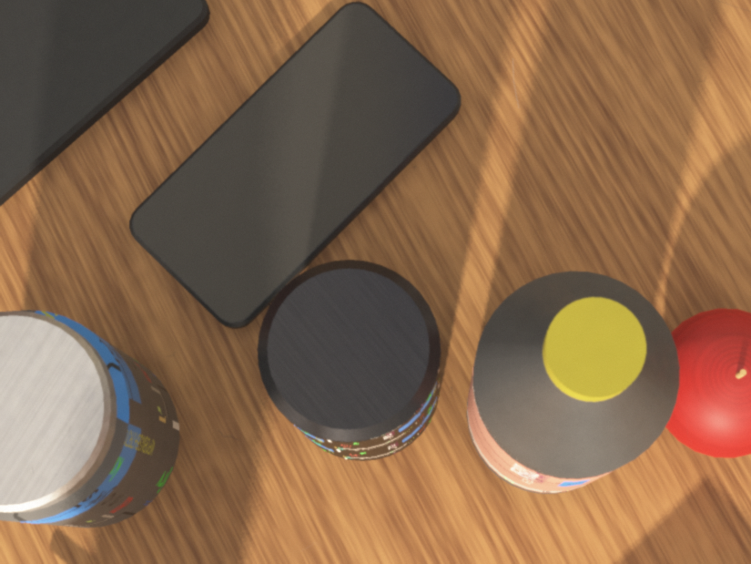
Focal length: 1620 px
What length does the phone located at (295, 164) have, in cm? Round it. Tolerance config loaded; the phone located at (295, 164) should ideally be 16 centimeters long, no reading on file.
15 centimeters

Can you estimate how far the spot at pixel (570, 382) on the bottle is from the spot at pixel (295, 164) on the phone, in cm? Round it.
26 centimeters

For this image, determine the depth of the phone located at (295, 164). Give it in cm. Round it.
71 centimeters

